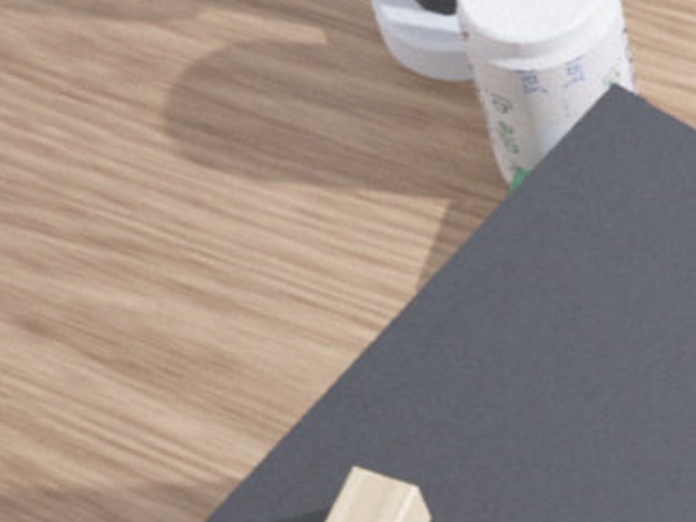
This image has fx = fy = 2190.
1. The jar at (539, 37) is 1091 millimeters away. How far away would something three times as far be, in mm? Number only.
3273
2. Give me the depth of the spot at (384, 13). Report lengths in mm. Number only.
1272
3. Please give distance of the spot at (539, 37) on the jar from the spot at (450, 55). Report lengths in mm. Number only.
167
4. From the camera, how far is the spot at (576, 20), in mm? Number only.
1091
